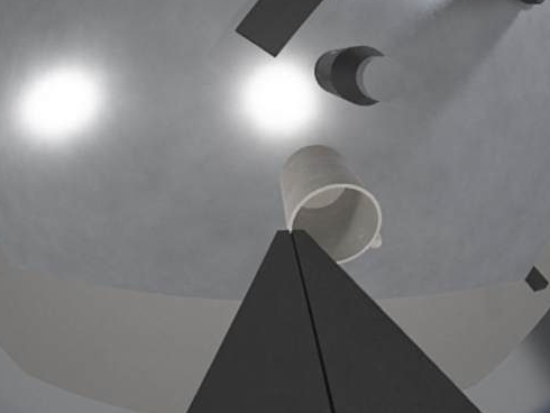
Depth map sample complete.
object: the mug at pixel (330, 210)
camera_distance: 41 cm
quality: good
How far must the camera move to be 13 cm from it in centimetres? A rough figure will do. 28 cm
